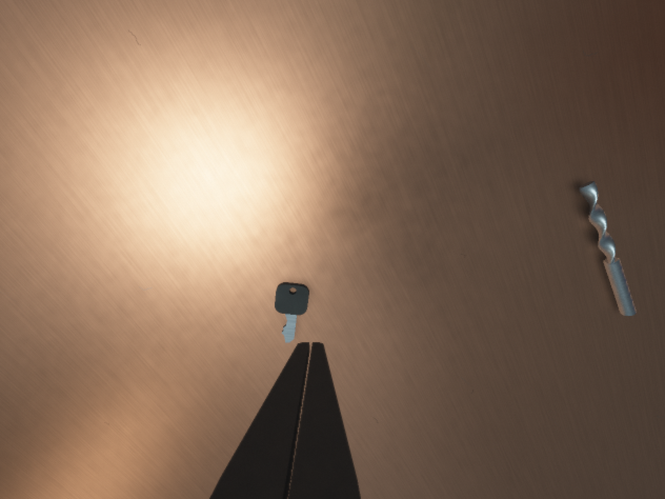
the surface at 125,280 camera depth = 0.167 metres
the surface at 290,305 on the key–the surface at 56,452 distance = 0.192 metres
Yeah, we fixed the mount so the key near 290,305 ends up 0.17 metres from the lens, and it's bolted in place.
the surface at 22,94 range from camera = 0.134 metres
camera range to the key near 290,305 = 0.17 metres
